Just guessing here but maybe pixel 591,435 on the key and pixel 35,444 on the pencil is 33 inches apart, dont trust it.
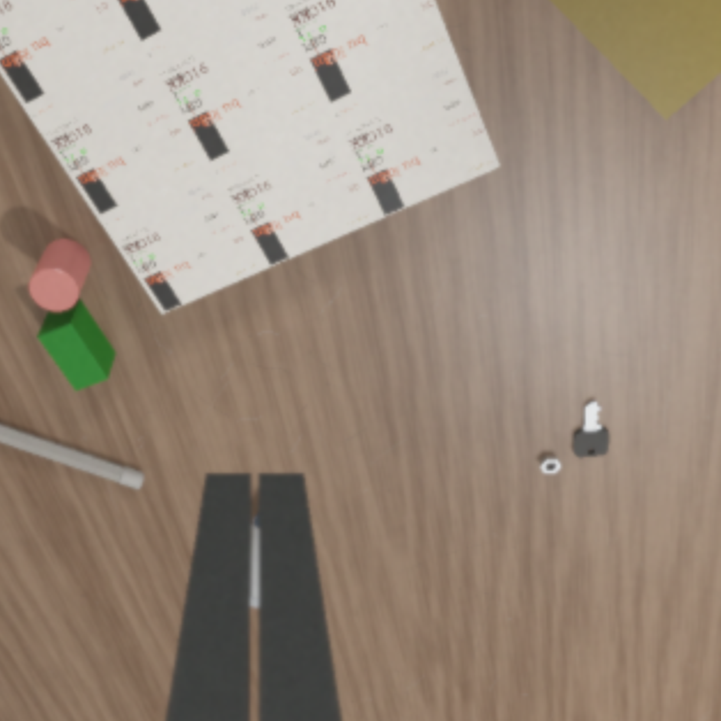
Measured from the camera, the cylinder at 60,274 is 15.8 inches away.
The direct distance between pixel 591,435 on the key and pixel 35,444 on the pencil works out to 12 inches.
